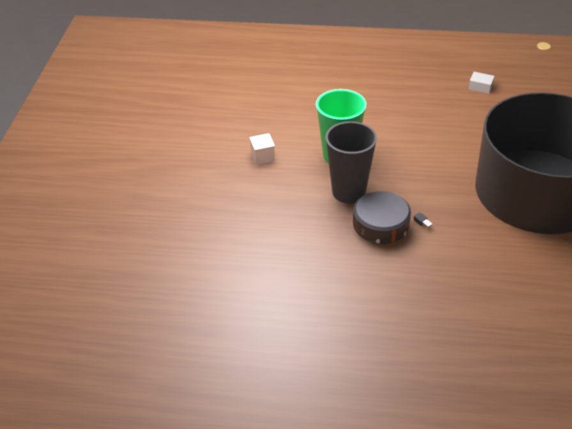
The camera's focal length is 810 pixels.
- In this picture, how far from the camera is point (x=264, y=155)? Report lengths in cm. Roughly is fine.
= 132
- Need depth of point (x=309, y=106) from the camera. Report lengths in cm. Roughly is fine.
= 144
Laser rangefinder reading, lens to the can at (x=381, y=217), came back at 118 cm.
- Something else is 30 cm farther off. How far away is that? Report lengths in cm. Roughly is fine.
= 148
